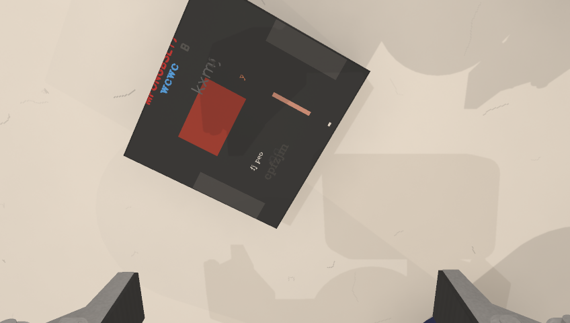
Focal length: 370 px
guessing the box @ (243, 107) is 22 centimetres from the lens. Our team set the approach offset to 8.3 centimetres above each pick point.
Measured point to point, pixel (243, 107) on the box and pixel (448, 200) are 13.2 centimetres apart.
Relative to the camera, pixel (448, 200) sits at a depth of 21.5 centimetres.
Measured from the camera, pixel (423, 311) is 24 centimetres away.
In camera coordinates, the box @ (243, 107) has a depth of 16.7 centimetres.
